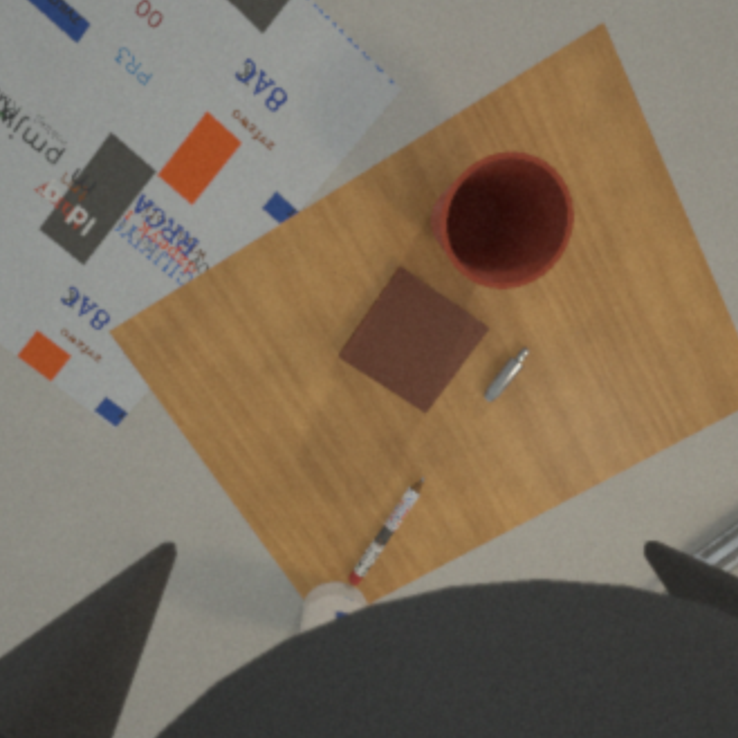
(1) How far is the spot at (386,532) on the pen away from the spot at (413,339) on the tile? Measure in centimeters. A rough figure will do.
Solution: 15
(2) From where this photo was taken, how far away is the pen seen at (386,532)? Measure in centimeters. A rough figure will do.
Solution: 42
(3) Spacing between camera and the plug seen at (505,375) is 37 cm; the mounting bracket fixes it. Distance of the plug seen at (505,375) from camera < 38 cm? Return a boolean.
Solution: true
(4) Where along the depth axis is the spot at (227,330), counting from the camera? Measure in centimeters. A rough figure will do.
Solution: 36
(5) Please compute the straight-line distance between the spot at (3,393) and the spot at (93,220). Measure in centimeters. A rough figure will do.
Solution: 13
